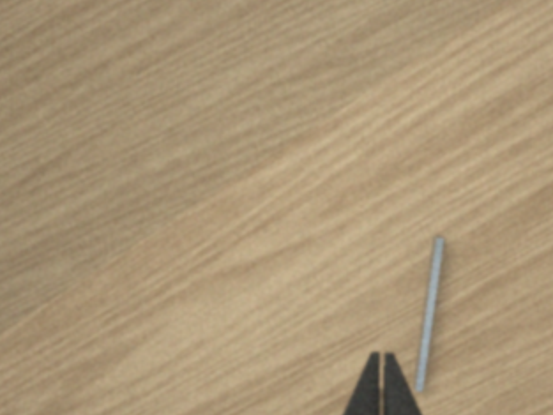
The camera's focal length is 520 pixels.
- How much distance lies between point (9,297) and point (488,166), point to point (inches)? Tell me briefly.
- Looks like 8.5 inches.
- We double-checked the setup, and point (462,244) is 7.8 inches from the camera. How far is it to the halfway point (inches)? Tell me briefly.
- Going by the figure you gave, it's 3.9 inches.
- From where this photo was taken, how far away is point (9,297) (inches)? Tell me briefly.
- 10.2 inches from the camera.
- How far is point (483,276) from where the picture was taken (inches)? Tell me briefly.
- The camera is 7.9 inches from point (483,276).
